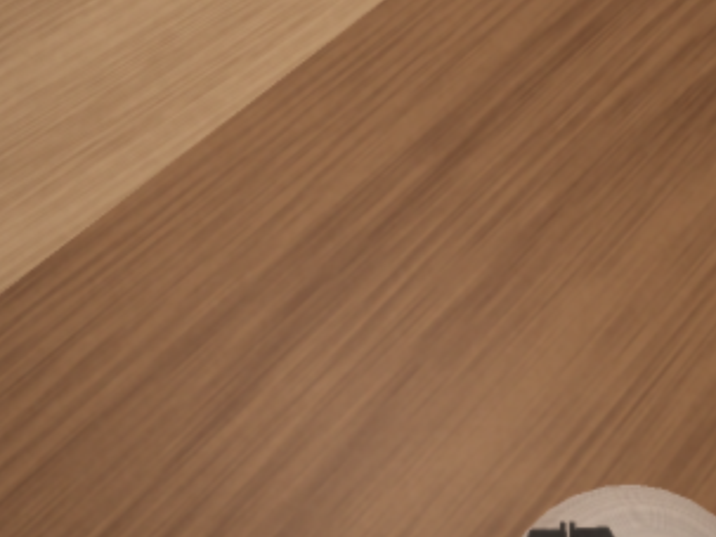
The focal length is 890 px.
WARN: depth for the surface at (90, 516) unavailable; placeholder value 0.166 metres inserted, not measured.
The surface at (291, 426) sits 0.236 metres from the camera.
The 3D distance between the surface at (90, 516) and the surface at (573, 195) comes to 0.156 metres.
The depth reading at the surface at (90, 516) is 0.23 metres.
